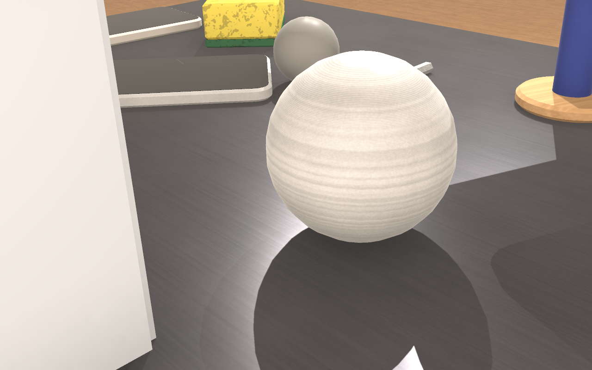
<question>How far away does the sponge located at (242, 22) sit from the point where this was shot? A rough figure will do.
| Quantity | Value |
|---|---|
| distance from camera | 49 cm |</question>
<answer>The distance from the camera to the sponge located at (242, 22) is 49 cm.</answer>
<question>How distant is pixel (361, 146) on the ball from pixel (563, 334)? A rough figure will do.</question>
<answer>The 3D distance between pixel (361, 146) on the ball and pixel (563, 334) comes to 8 cm.</answer>
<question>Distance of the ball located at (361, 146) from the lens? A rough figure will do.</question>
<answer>The depth of the ball located at (361, 146) is 21 cm.</answer>
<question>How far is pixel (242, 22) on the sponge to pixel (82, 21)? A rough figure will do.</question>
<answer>The 3D distance between pixel (242, 22) on the sponge and pixel (82, 21) comes to 36 cm.</answer>
